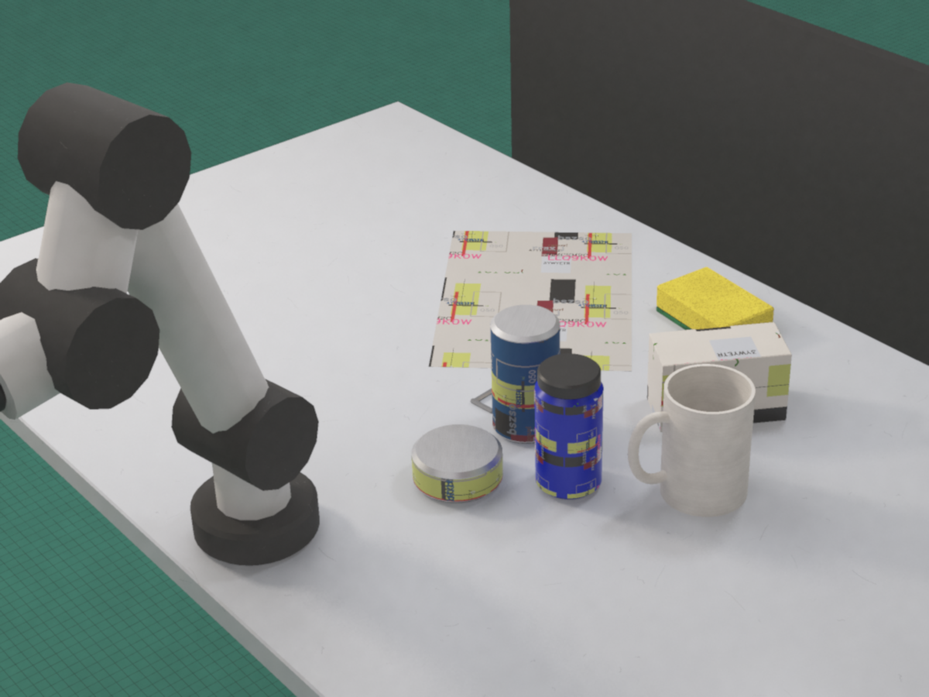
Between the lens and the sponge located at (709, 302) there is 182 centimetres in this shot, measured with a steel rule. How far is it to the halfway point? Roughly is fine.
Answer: 91 centimetres.
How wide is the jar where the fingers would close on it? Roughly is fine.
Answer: 6 centimetres.
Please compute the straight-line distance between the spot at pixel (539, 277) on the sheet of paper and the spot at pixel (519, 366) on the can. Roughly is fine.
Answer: 34 centimetres.
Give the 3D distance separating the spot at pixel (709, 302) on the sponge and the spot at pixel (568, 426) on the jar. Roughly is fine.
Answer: 35 centimetres.
